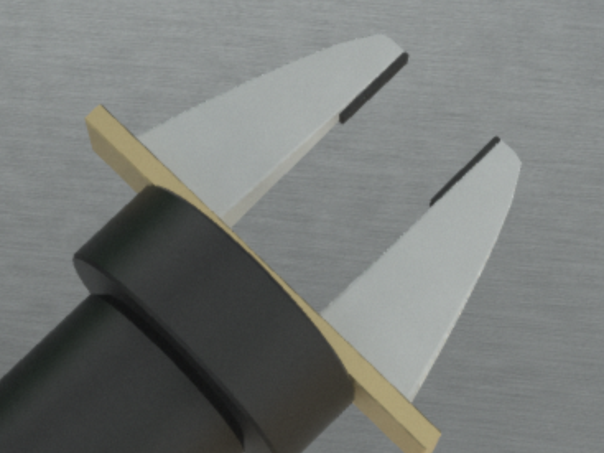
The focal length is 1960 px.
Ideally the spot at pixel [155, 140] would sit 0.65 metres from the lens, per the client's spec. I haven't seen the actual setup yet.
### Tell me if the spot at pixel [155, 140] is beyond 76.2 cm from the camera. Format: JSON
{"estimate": false}

